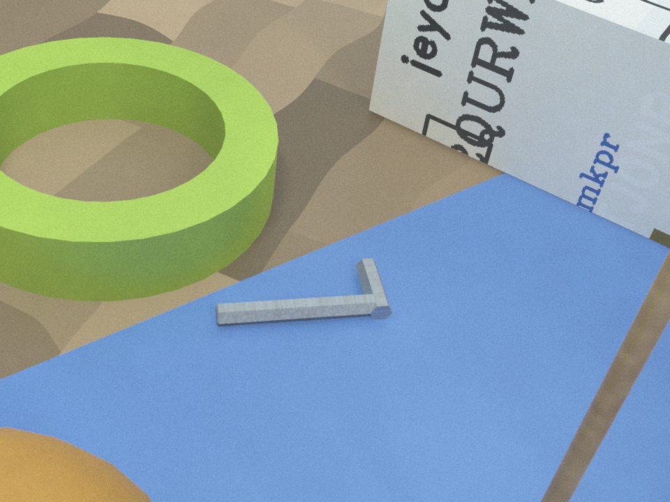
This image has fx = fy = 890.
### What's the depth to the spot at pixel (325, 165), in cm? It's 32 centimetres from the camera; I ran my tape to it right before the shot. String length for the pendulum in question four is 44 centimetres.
32

